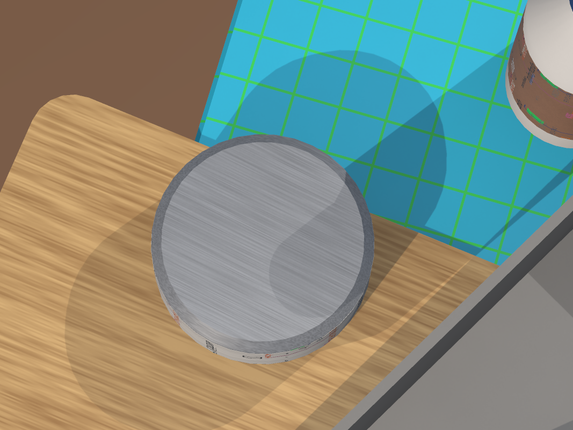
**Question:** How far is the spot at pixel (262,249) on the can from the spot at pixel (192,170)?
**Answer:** Roughly 4.1 cm.

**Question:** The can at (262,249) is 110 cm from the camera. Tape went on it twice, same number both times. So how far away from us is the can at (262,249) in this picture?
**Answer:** Based on your figure, 110 cm.

